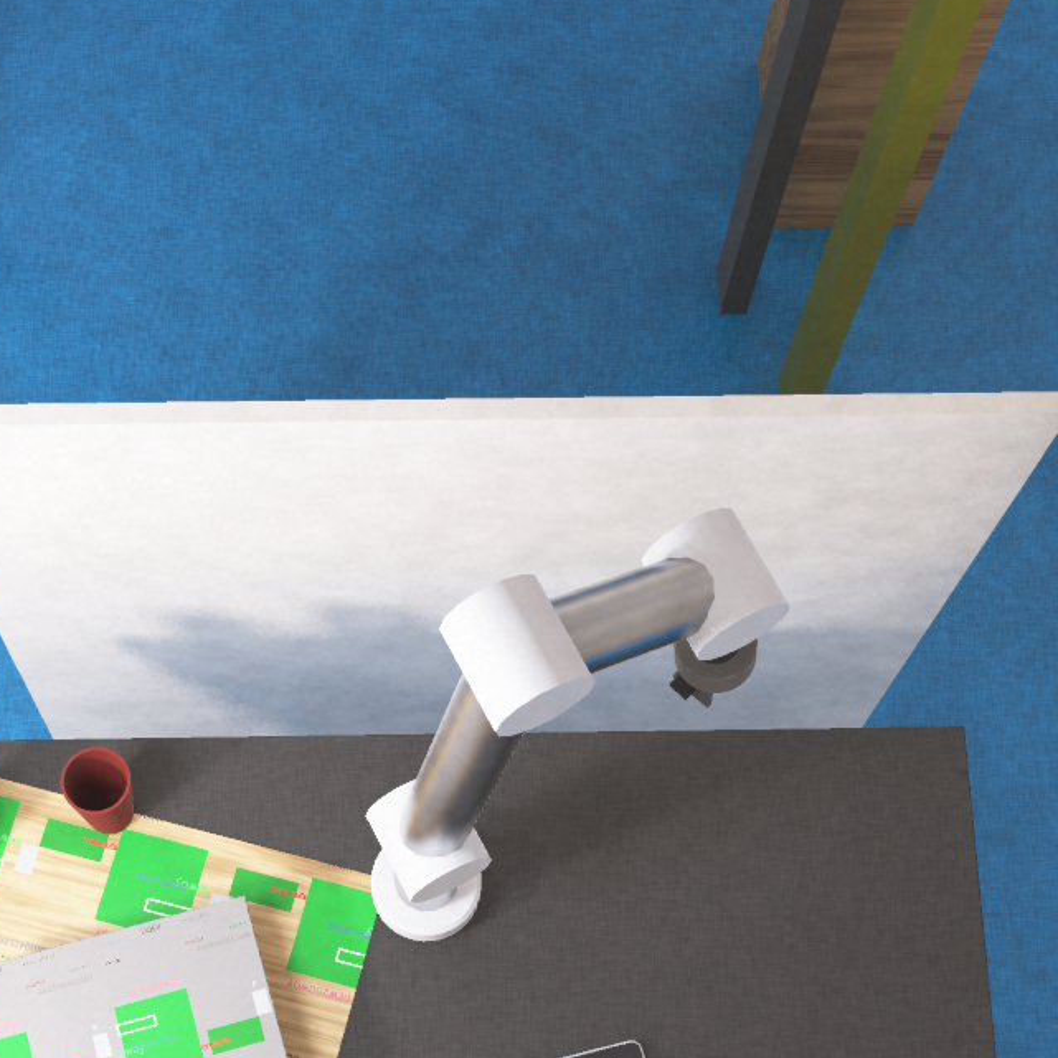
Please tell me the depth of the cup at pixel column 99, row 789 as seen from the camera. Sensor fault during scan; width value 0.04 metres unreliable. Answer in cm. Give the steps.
Physical span ≈ 8.5 cm
Edge pixels: (72, 758), (131, 817)
Apparent span = sqrt((131 - 72)^2 + (817 - 758)^2) = 83 px
Focal length ≈ 2190 px
Depth = focal length * physical span / apparent span = 2190 * 8.5 / 83 = 224.3 cm
